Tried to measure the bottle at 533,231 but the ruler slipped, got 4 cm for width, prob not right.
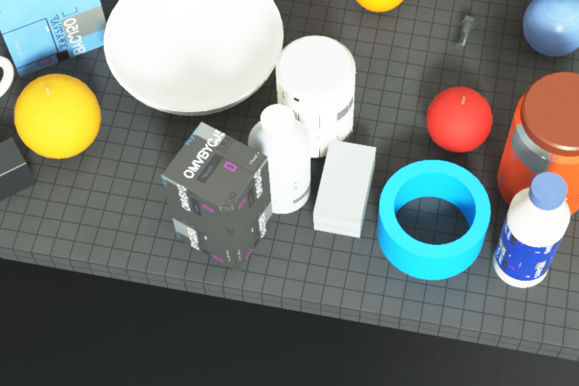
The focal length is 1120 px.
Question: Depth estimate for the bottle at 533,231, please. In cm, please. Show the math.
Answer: Physical size ~ 5.0 cm
Endpoints: (506, 220), (561, 238)
Size in the image = sqrt((561 - 506)**2 + (238 - 220)**2) = 58 px
Distance from the camera = focal length * physical size / size in the image = 1120 * 5.0 / 58 = 96.6 cm
